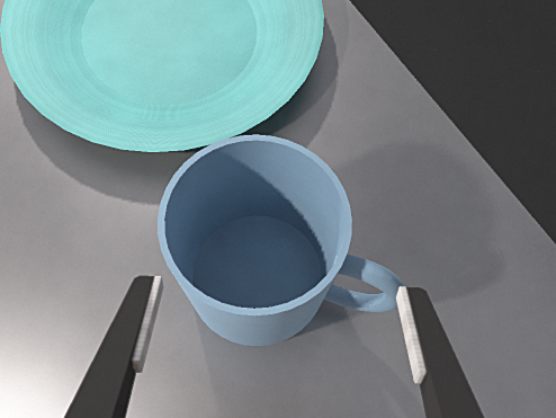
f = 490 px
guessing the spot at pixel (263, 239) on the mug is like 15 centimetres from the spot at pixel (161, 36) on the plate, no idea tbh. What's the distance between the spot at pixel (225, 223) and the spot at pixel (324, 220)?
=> Roughly 7.8 centimetres
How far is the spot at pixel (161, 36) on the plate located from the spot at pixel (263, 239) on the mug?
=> Roughly 17.4 centimetres
